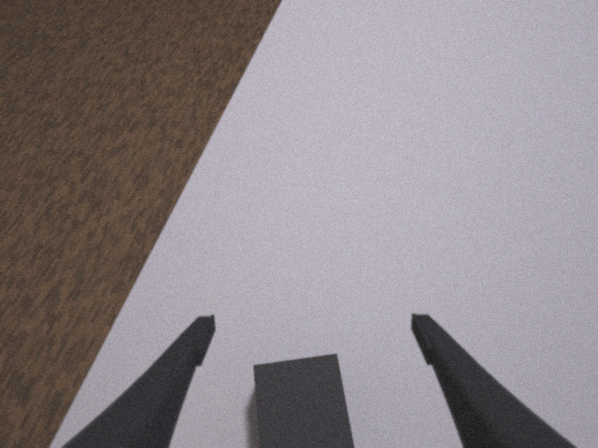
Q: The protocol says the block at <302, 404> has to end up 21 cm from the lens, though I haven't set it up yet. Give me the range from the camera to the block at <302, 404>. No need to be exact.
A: About 27 cm from the camera.
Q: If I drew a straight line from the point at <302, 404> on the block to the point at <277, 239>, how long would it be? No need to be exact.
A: Straight line: 16 cm.
